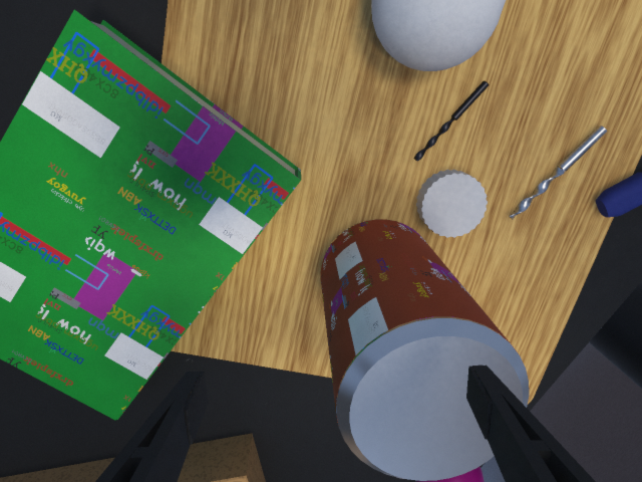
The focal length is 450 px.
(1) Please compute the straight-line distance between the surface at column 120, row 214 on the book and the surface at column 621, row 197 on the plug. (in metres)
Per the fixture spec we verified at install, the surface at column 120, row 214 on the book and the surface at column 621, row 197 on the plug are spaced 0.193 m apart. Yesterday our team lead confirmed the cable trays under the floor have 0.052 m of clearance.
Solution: I'll go with the given 0.193 m.
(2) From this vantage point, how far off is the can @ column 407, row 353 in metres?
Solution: 0.104 m.
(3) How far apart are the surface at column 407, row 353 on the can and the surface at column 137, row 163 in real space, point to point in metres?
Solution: Straight line: 0.11 m.
